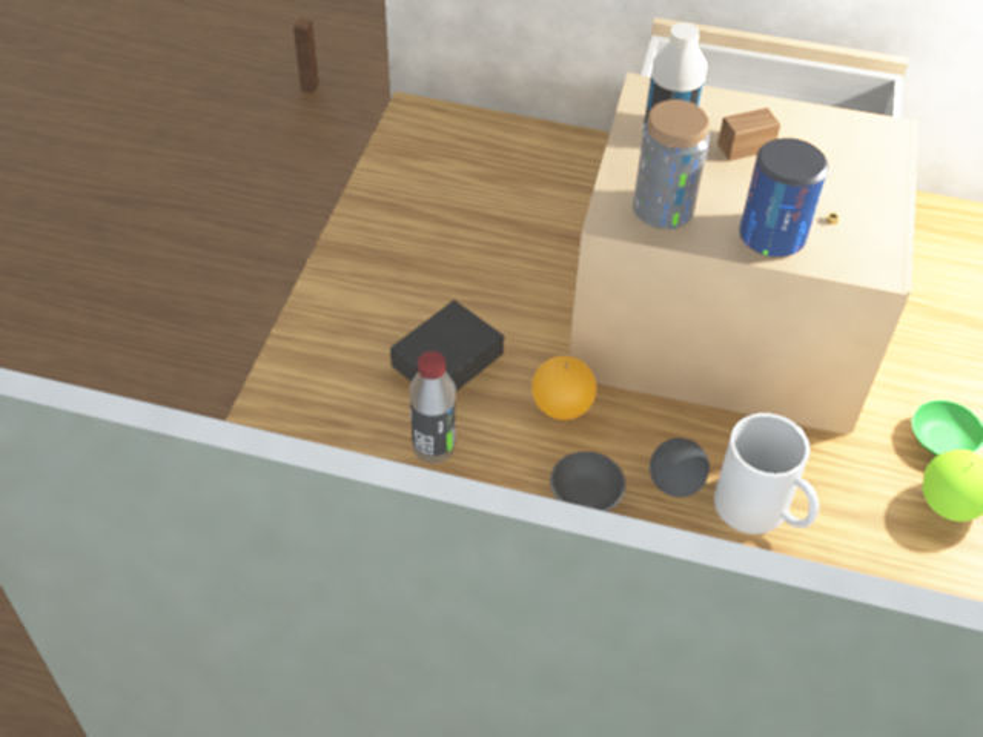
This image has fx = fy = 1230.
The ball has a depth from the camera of 1.37 meters.
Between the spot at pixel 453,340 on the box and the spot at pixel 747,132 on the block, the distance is 0.43 meters.
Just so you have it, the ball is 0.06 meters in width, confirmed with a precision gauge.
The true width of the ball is 0.06 meters.
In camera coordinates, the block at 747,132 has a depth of 1.29 meters.
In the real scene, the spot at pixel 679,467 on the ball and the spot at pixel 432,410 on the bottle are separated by 0.26 meters, point to point.
